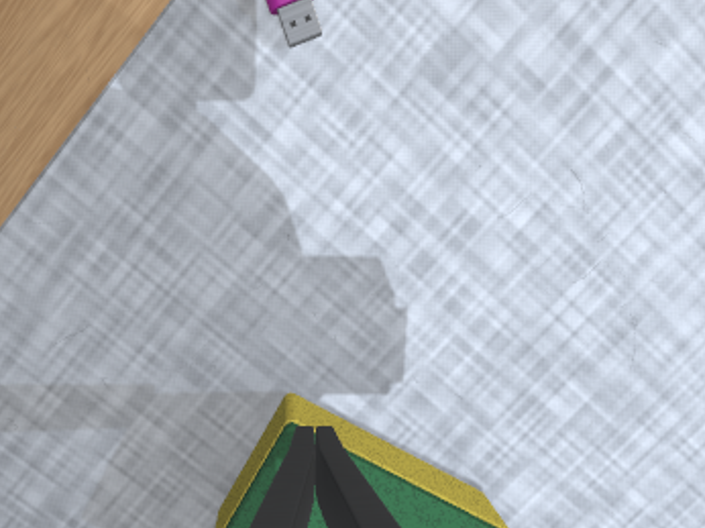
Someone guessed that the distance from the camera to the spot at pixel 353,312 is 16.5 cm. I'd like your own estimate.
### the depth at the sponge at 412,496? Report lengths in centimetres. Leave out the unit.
17.4

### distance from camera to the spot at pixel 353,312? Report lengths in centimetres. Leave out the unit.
20.3

